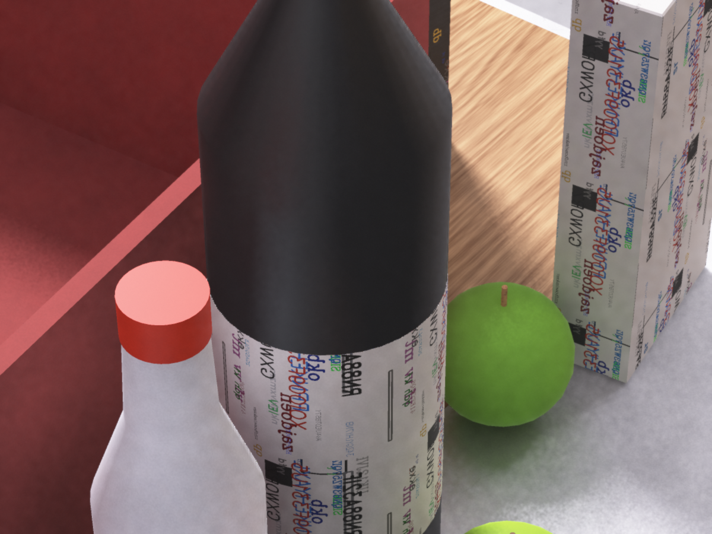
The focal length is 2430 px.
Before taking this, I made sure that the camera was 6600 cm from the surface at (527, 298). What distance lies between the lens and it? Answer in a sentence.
It looks closer to 102.3 cm, so I'd double-check that 6600 cm.
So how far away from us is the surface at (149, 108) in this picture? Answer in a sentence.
I'd say 114.7 cm.
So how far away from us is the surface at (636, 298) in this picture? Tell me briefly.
Approximately 103.2 cm.
